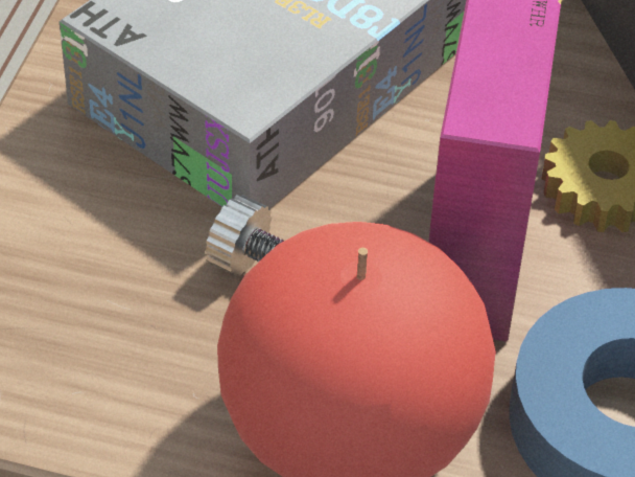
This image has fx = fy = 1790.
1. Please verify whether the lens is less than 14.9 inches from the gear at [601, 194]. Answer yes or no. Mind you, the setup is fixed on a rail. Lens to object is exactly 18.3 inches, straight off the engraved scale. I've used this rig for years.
No.
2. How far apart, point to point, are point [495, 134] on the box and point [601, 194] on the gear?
About 3.1 inches.
